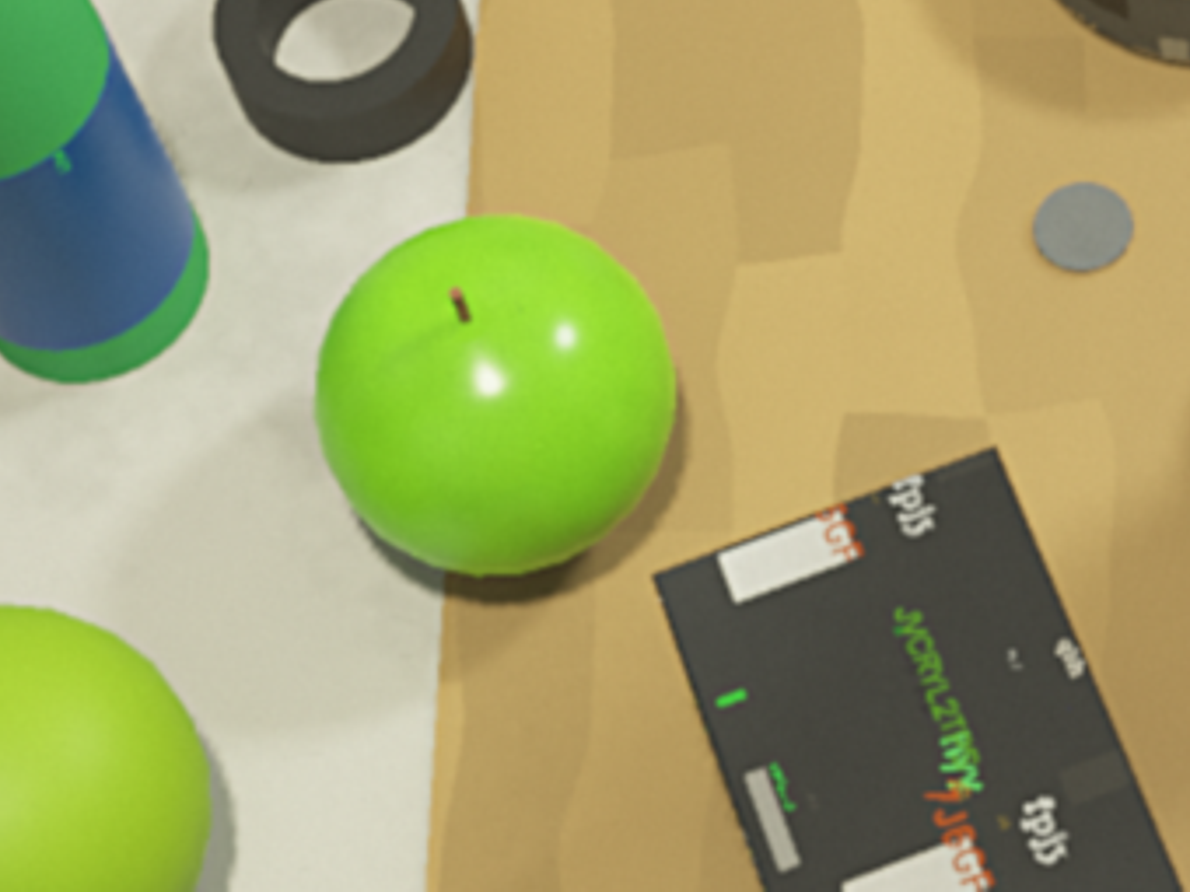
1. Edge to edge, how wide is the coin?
approximately 1.9 centimetres
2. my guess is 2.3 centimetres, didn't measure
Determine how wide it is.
approximately 1.9 centimetres
